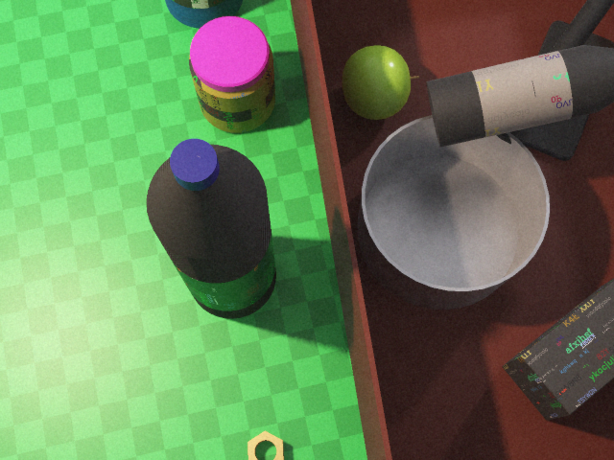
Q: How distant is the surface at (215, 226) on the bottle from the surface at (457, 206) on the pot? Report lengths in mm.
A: about 347 millimeters
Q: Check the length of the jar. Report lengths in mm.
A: about 122 millimeters
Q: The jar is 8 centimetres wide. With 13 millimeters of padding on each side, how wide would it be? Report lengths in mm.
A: 106 millimeters
